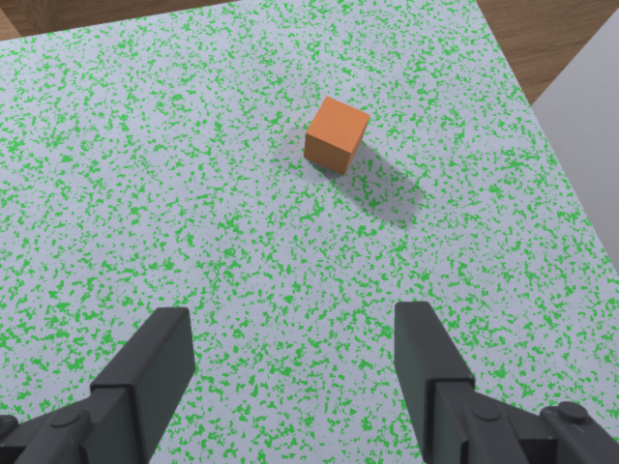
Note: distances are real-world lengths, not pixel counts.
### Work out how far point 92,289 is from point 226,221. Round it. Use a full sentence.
Measured in 3D, the distance from point 92,289 to point 226,221 is 11 centimetres.

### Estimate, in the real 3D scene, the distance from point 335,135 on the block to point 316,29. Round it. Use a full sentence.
The Euclidean distance from point 335,135 on the block to point 316,29 measures 15 centimetres.

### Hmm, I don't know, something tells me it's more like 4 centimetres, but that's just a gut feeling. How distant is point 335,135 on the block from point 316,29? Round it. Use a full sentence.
Between point 335,135 on the block and point 316,29, the distance is 15 centimetres.

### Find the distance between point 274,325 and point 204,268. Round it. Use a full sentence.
From point 274,325 to point 204,268 it is 7 centimetres.

